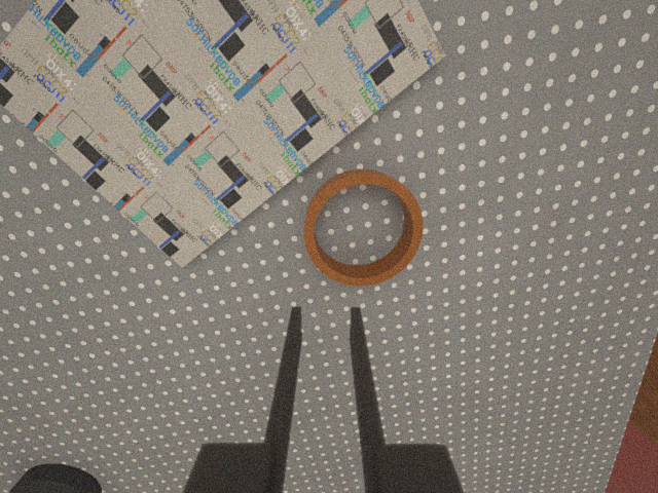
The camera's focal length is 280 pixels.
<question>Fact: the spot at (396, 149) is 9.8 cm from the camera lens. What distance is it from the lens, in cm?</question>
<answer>9.8 cm</answer>
